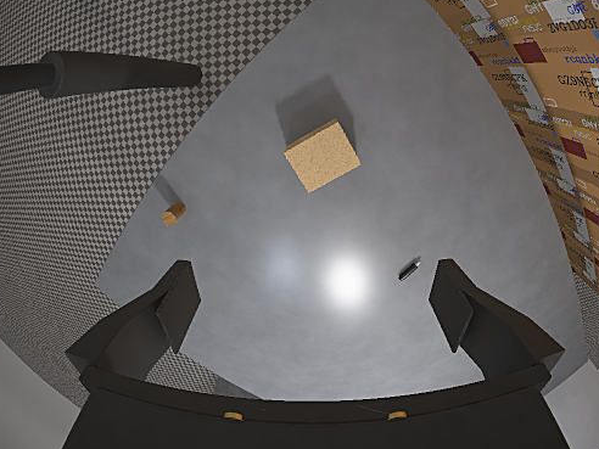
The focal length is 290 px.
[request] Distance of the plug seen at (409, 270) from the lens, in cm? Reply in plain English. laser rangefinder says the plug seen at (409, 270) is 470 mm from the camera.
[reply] It's 47 centimetres, as stated.
